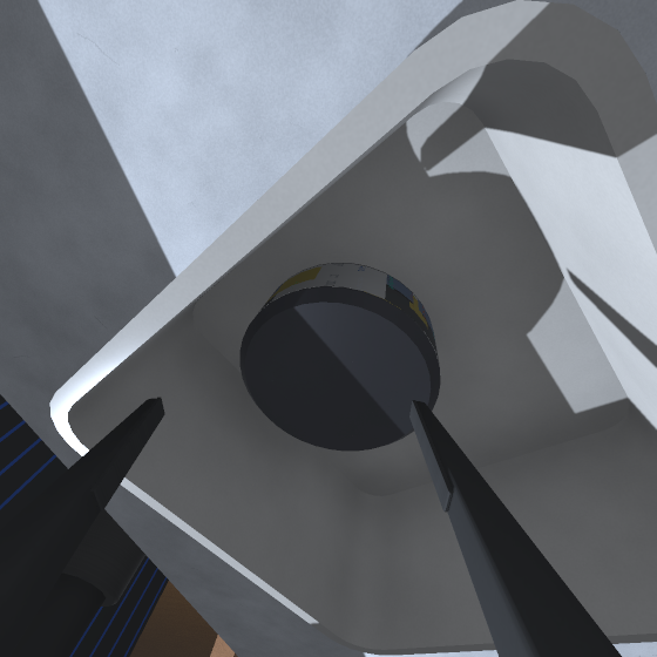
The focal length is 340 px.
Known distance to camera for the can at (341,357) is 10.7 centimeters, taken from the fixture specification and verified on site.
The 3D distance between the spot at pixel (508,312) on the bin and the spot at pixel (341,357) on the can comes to 6.3 centimeters.
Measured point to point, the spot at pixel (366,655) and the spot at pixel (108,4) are 45.8 centimeters apart.
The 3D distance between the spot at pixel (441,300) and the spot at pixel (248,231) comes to 8.7 centimeters.
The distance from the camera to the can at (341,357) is 10.7 centimeters.
